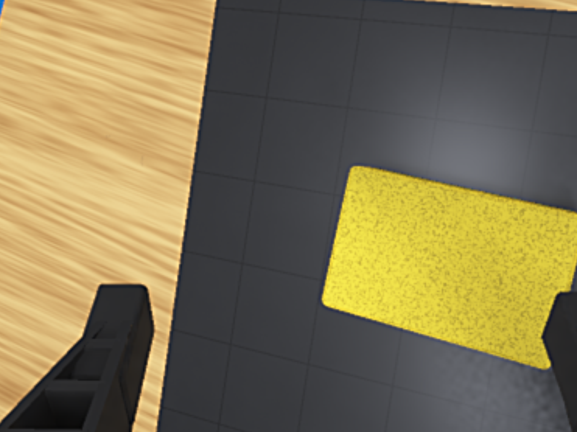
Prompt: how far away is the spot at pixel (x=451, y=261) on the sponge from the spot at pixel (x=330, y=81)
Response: Approximately 11.8 cm

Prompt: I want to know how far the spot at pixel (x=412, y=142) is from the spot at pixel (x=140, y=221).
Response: Approximately 16.4 cm

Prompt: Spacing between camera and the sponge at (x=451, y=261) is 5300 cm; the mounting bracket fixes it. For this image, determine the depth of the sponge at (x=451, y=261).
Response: 5300 cm can't be right. It looks like about 29.7 cm.

